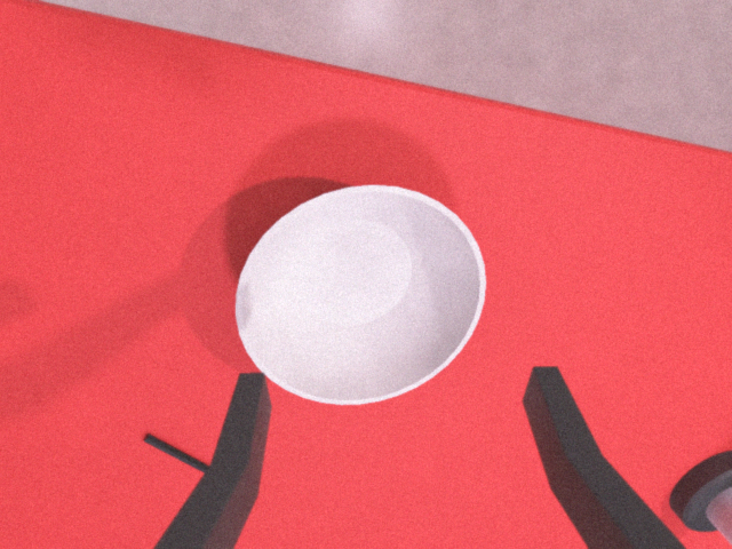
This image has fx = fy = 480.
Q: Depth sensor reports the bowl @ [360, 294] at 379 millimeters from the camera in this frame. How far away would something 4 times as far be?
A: 1516 millimeters
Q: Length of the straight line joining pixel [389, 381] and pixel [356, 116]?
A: 197 millimeters
